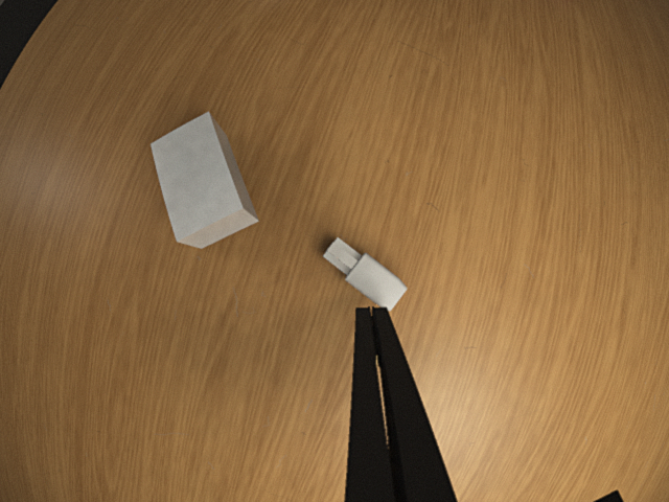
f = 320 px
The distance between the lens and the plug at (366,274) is 14.9 cm.
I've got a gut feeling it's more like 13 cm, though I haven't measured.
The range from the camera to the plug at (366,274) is 14.9 cm.
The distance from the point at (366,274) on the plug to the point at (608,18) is 38.8 cm.
